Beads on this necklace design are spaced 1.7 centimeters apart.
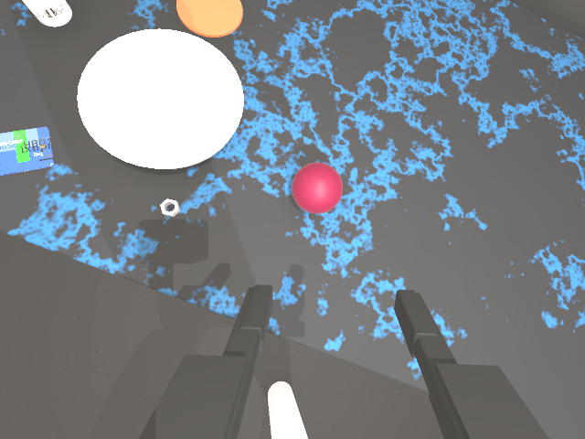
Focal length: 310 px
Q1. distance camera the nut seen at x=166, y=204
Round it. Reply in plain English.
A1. About 40 centimeters.

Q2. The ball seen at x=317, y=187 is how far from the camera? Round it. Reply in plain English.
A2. The camera is 37 centimeters from the ball seen at x=317, y=187.

